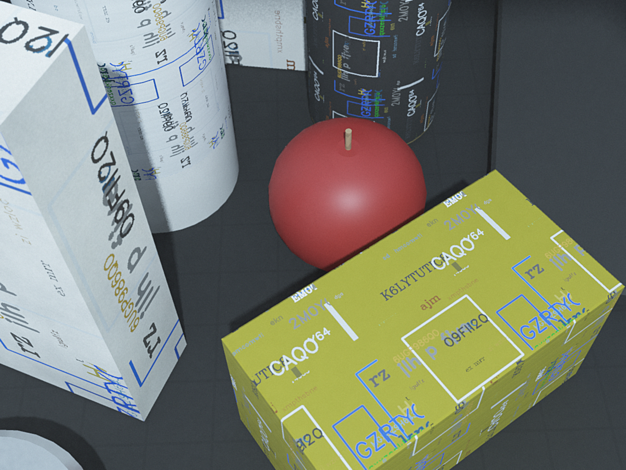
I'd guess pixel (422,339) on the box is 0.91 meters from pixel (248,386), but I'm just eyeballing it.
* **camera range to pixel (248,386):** 0.276 meters
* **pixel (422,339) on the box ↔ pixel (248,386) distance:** 0.061 meters
